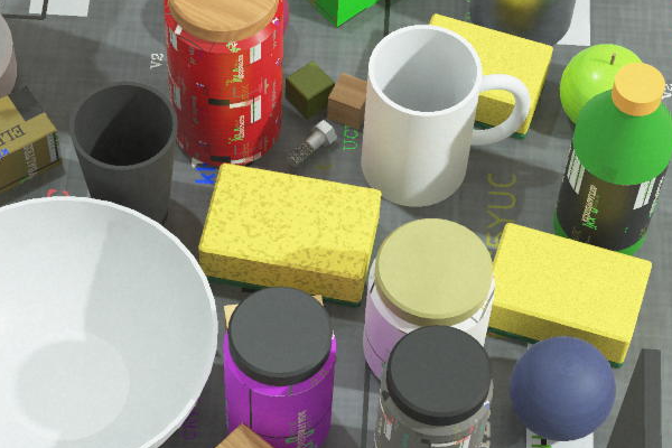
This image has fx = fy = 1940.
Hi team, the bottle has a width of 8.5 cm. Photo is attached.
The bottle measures 8.5 cm across.
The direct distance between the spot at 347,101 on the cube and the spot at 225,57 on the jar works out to 19 cm.
